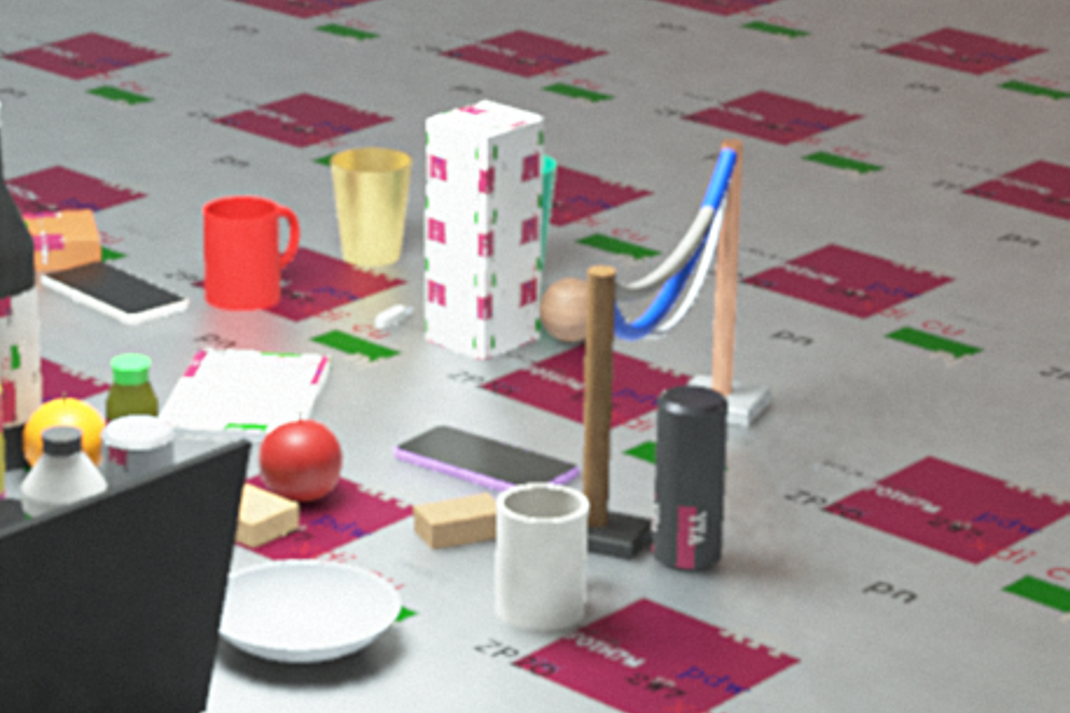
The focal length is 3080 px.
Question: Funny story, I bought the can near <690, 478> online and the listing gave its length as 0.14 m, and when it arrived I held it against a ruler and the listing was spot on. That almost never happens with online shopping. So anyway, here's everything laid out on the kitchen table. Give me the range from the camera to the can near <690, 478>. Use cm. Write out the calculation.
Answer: Real span ≈ 14.0 cm (given)
Opposite edges: (686, 569), (693, 387)
Span in pixels = √((693 − 686)² + (569 − 387)²) = 182 px
Depth = focal length × real span / span in pixels = 3080 × 14.0 / 182 = 236.9 cm
